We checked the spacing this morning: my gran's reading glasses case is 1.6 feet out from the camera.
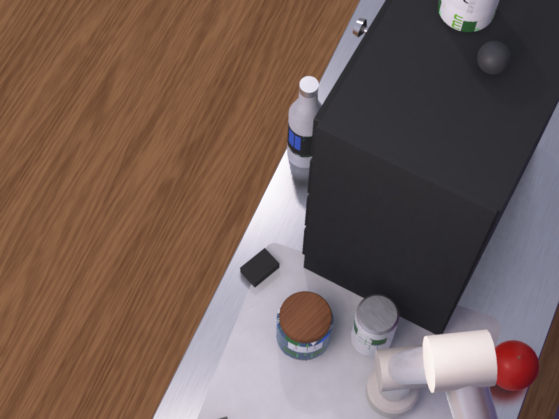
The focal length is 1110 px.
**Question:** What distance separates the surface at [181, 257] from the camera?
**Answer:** 8.9 feet

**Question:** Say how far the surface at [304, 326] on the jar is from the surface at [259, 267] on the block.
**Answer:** 0.5 feet

